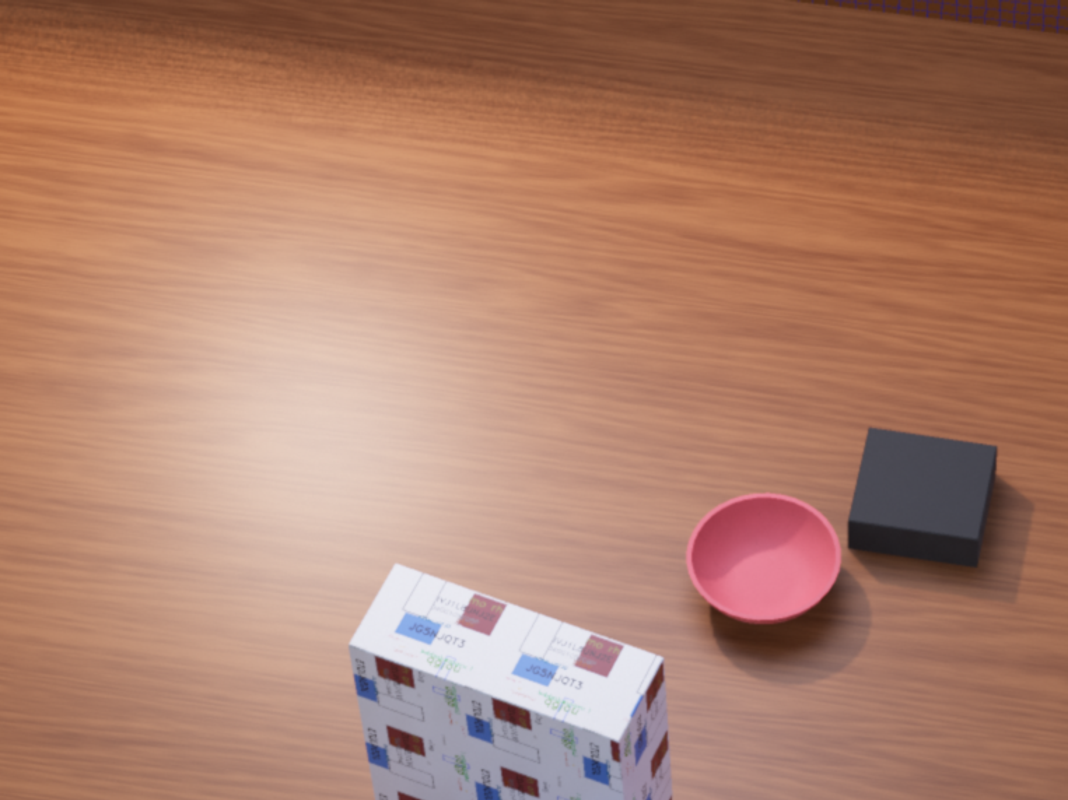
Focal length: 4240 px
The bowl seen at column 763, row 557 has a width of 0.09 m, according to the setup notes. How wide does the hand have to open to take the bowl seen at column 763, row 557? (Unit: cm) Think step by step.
Real size ≈ 9.0 cm (your figure)
No estimate is needed, so the answer is 9.0 cm.
